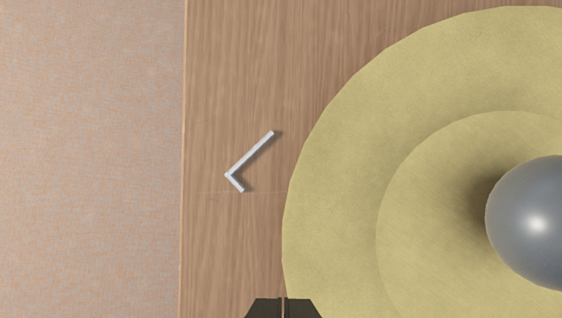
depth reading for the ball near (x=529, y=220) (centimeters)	17.3
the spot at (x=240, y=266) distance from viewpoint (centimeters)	23.4
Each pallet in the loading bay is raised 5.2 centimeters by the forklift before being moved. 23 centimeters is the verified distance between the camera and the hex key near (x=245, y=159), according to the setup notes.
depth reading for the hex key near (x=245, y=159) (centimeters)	23
